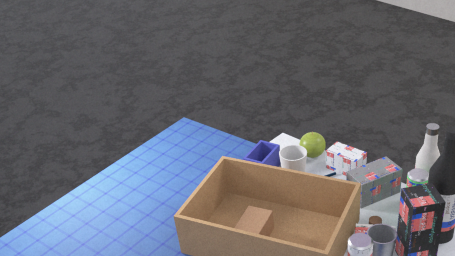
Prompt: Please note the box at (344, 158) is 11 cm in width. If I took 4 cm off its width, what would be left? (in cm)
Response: 7 cm

